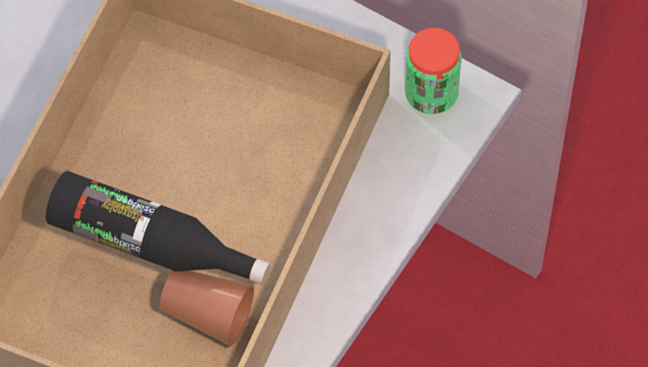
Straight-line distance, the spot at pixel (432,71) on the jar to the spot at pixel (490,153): 0.7 m.
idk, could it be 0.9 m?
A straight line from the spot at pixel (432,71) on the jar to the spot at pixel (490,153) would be 0.7 m long.
